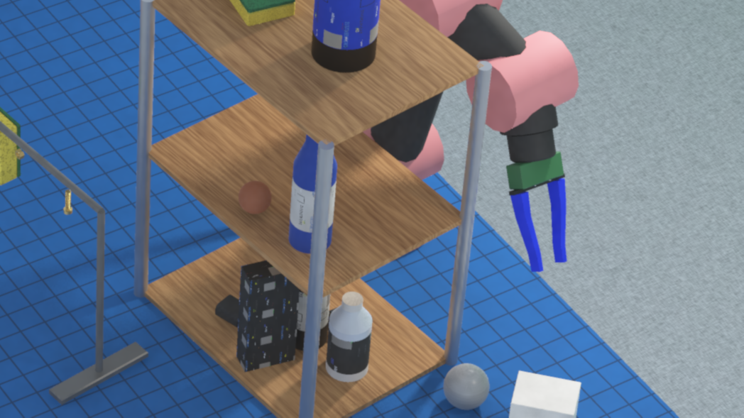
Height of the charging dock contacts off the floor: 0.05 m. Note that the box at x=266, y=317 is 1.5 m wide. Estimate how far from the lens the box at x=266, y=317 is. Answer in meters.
4.57 m
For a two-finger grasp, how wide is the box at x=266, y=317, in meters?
Roughly 0.09 m. The 1.5 m figure must have the wrong number or unit.
